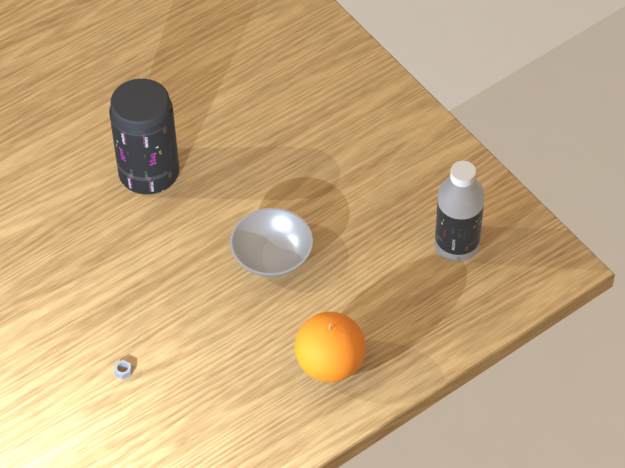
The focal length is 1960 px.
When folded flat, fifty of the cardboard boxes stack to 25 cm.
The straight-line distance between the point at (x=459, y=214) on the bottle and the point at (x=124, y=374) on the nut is 44 cm.
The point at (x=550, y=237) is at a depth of 245 cm.
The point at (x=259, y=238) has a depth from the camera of 244 cm.
